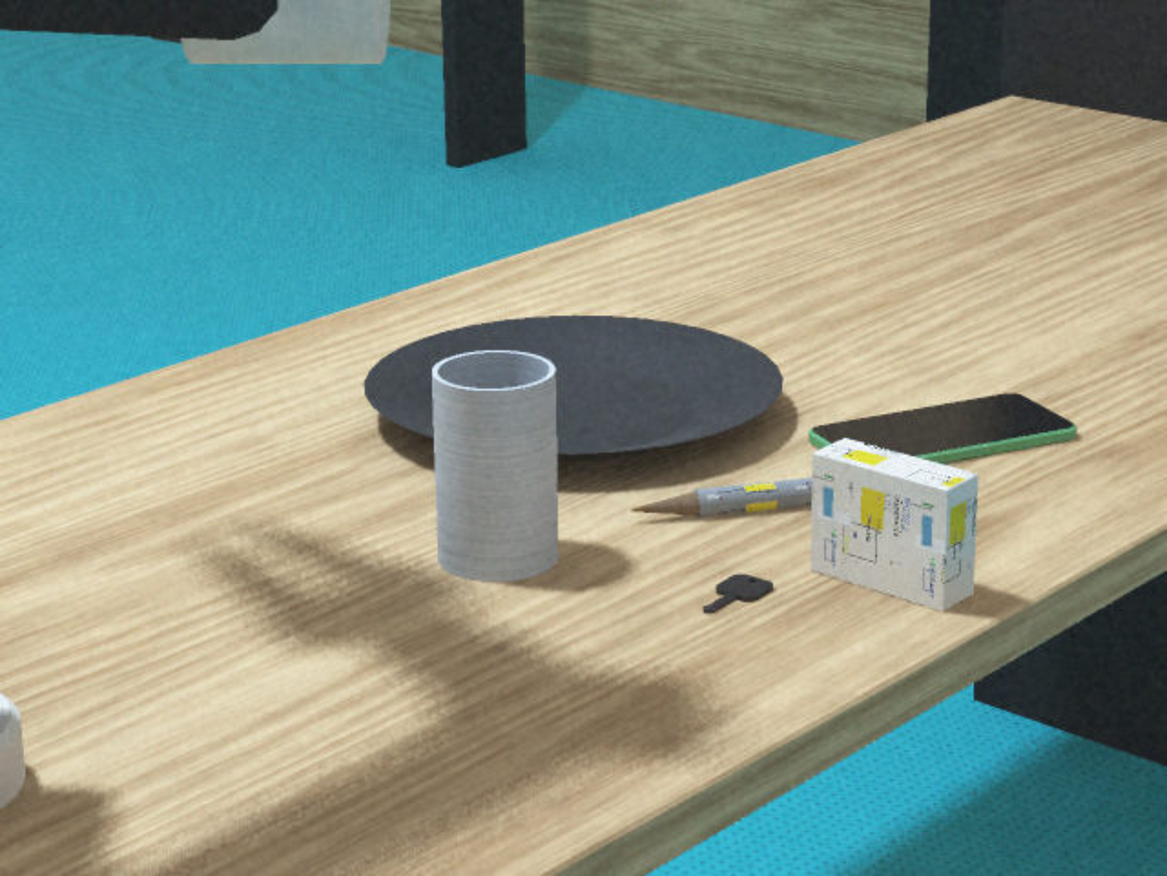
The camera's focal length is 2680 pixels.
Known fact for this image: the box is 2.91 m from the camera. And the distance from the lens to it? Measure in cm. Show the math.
Distance = 291.0 cm (as stated)
There's nothing to calculate: the depth is 291.0 cm.
